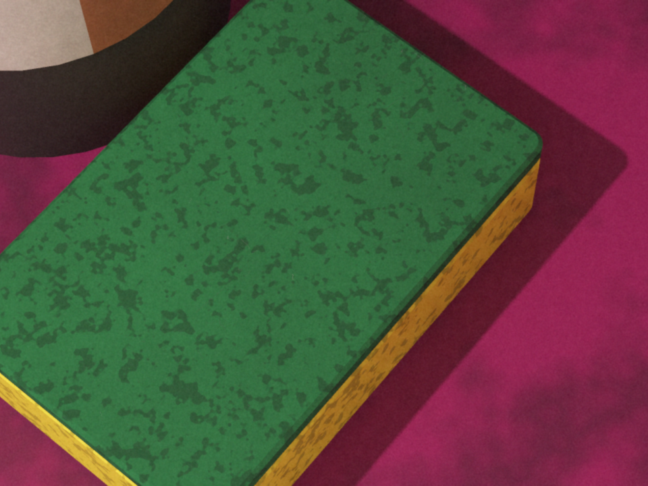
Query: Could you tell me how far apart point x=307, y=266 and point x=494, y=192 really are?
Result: Close to 0.042 meters.
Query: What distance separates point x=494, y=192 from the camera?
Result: It's roughly 0.389 meters from the lens.
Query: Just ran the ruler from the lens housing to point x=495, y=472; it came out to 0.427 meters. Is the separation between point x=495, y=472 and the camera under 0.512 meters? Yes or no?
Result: Yes
